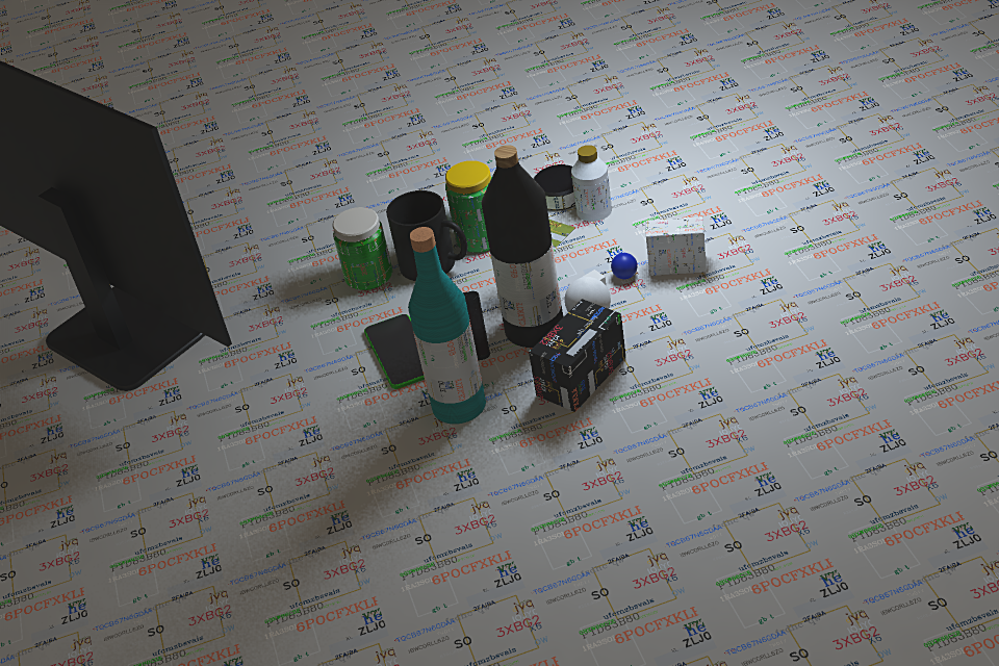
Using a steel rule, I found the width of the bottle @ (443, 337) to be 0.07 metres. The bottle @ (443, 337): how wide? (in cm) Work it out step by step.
True size = 7.0 cm (your figure)
No estimate is needed, so the answer is 7.0 cm.
